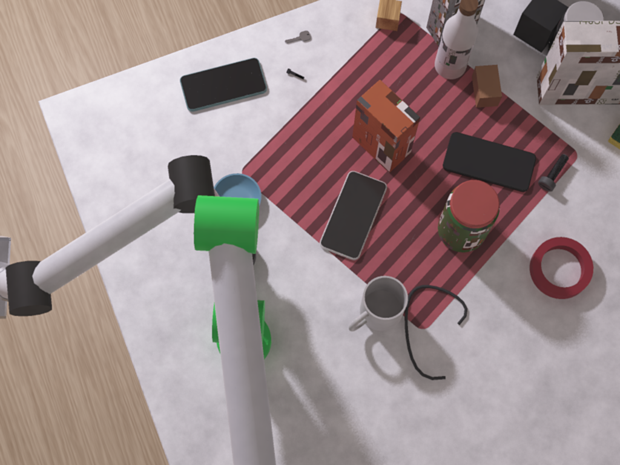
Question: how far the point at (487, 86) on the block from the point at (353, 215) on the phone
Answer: About 0.34 metres

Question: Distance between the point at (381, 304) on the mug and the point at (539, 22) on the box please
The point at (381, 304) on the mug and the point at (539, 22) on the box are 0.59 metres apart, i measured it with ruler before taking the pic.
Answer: 0.59 metres

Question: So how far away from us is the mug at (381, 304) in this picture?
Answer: About 1.83 metres

